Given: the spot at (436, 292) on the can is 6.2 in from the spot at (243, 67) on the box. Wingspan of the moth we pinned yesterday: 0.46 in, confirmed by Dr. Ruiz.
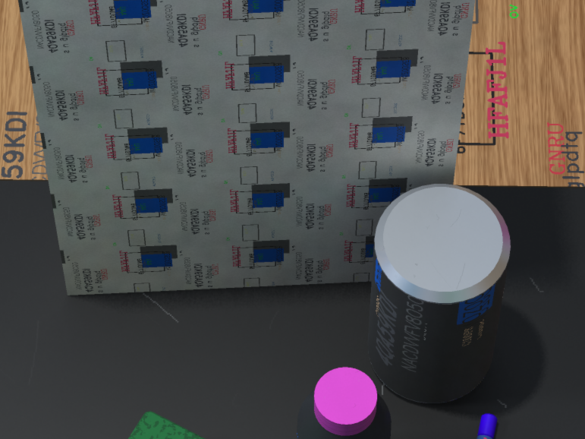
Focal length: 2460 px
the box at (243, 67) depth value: 47.1 in
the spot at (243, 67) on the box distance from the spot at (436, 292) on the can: 6.2 in
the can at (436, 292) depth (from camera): 49.3 in
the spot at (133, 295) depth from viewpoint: 55 in
